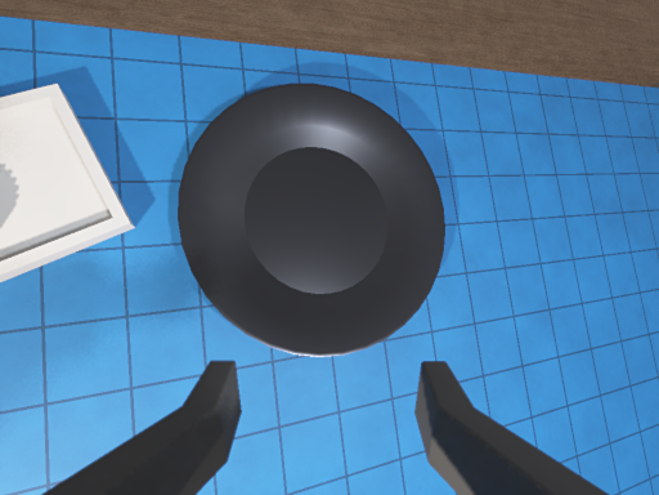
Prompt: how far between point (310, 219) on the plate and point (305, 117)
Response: 90 millimeters.

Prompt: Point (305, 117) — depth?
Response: 310 millimeters.

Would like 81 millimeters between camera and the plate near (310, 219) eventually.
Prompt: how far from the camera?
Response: 308 millimeters.

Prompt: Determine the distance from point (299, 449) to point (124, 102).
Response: 308 millimeters.

